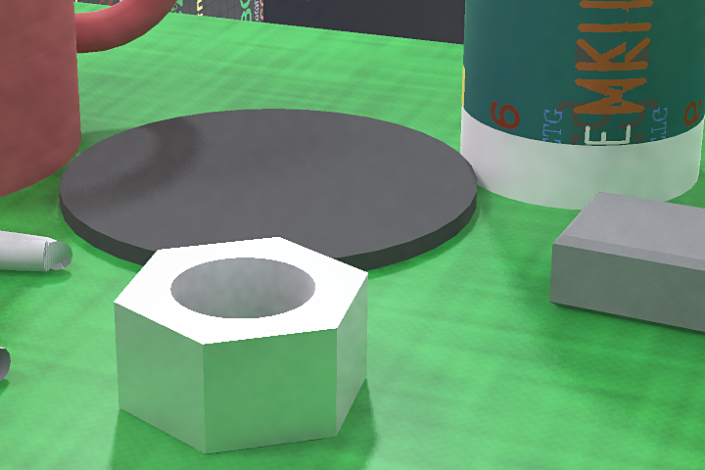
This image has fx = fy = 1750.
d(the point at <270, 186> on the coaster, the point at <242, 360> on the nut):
10.8cm
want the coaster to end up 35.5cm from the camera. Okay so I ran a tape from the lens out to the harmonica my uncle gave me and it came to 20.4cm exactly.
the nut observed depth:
28.2cm
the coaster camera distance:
38.5cm
